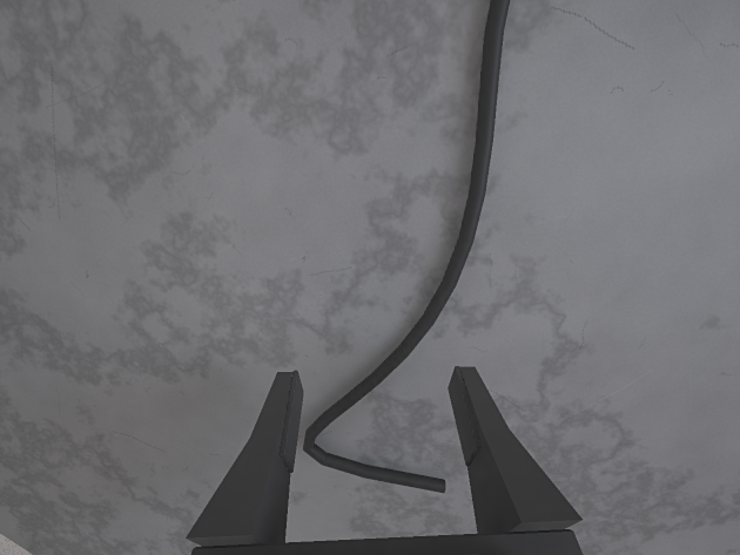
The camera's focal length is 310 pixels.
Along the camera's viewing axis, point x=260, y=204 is 13 cm out.
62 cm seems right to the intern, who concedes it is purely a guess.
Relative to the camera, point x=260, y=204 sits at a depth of 13 cm.
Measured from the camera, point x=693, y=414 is 14 cm away.
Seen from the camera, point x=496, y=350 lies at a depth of 14 cm.
